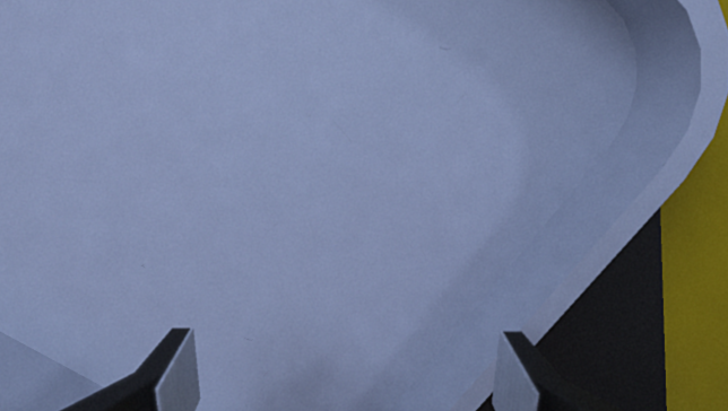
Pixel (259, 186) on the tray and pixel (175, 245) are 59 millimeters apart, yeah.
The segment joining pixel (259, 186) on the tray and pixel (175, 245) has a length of 59 millimeters.
